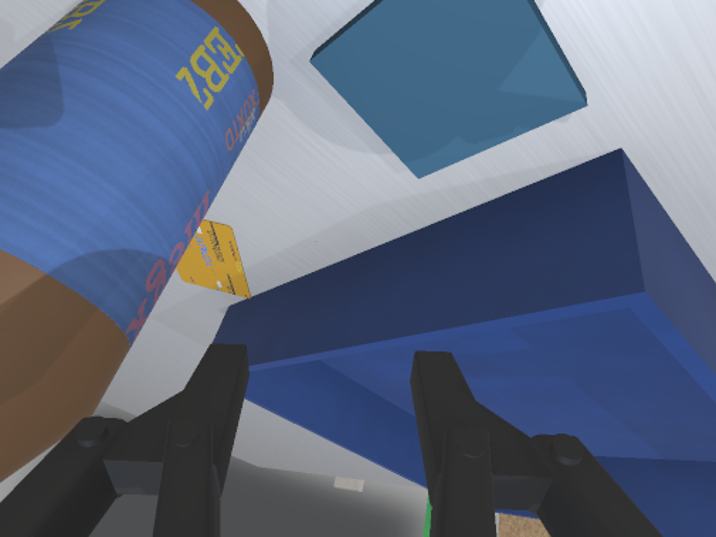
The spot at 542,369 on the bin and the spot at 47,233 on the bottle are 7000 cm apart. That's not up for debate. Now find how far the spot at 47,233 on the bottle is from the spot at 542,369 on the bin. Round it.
7000 cm can't be right. It looks like about 28 cm.
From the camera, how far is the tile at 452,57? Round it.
Close to 13 cm.
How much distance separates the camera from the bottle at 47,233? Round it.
It's roughly 8 cm from the lens.
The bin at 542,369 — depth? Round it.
About 29 cm from the camera.
